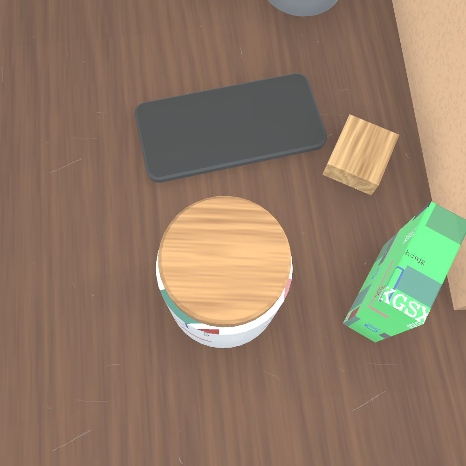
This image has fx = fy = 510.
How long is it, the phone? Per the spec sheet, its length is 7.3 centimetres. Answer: 7.3 centimetres
